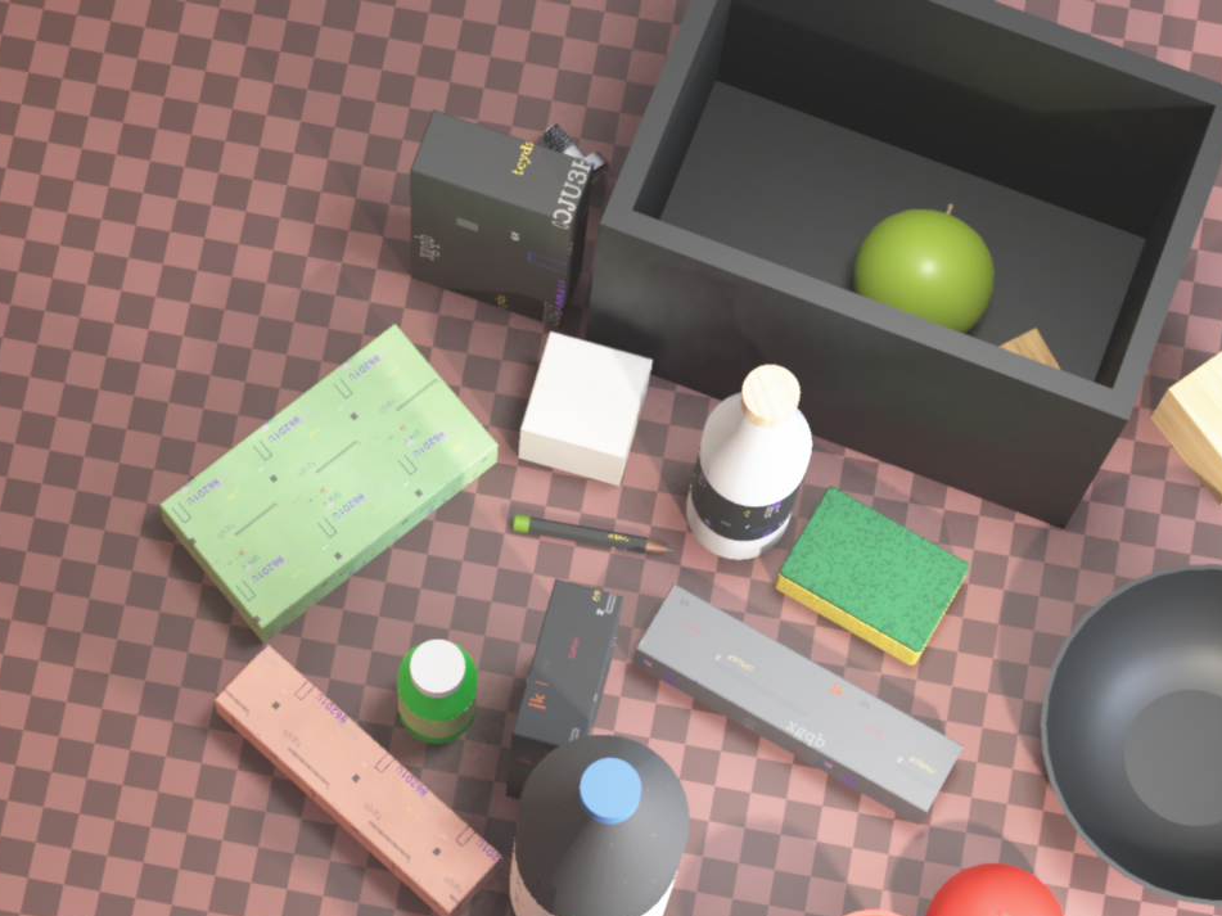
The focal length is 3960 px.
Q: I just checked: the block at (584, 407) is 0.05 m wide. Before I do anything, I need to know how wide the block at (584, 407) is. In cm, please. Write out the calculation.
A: Real size ≈ 5.0 cm (as stated)
So the width is 5.0 cm.
